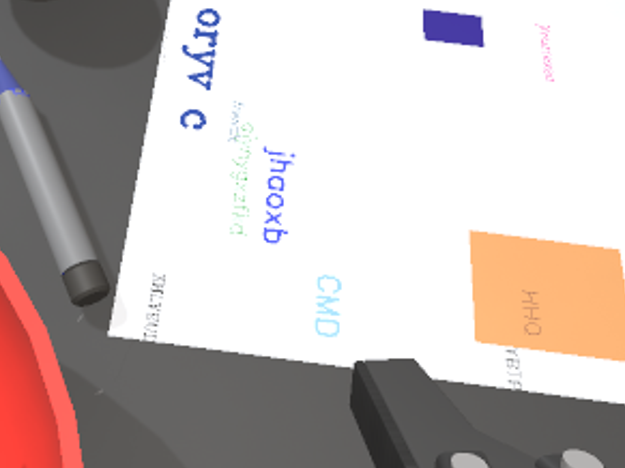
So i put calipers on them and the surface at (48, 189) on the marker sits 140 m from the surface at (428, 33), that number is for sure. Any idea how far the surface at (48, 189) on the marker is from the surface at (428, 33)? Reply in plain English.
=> I think there's been a mix-up: it looks like 141 millimetres, not 140 m.
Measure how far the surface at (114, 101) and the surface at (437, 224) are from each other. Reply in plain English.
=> 107 millimetres or so.
